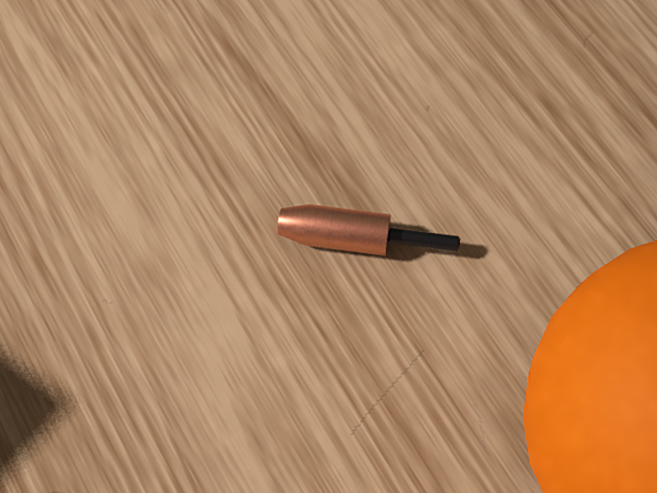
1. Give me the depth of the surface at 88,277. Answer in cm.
Approximately 32.1 cm
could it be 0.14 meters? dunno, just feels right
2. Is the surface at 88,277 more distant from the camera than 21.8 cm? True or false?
True
